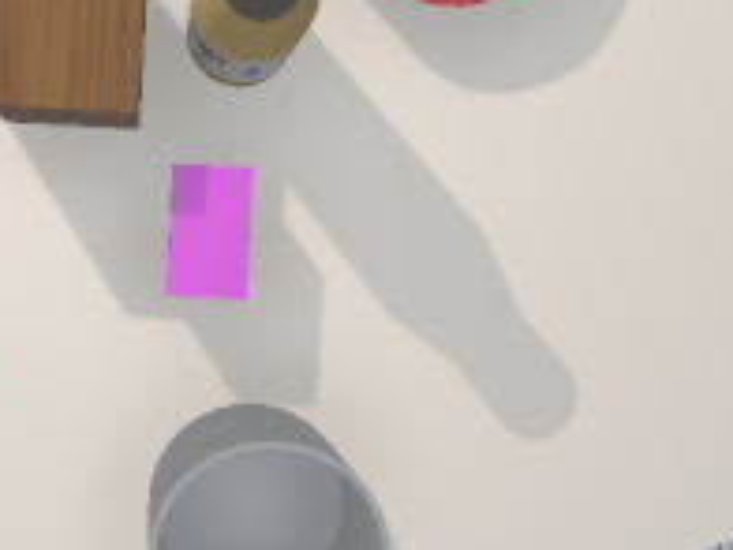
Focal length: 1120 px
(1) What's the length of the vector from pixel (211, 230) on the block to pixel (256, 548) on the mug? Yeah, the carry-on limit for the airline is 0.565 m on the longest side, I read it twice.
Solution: 0.148 m
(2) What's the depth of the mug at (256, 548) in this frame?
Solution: 0.501 m
